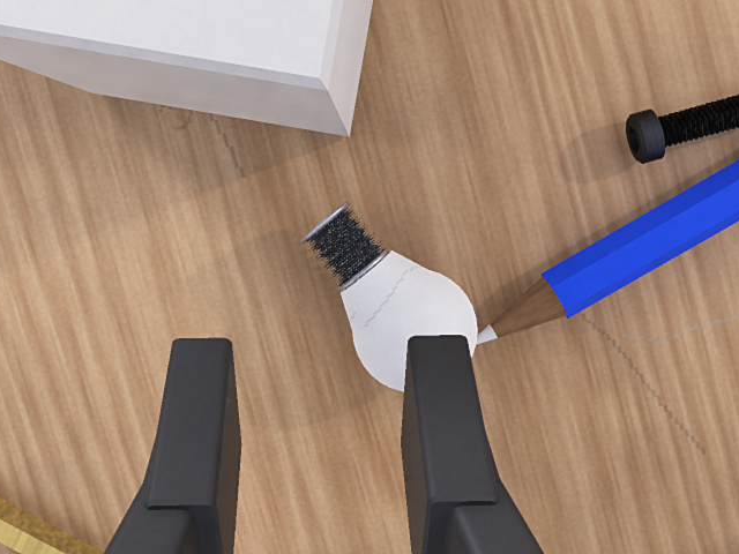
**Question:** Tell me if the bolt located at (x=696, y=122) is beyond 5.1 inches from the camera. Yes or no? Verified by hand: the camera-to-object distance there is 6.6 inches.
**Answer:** yes

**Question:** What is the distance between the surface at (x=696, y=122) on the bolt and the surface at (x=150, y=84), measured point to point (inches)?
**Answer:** 3.8

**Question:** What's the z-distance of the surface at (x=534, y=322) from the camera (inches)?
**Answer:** 6.7

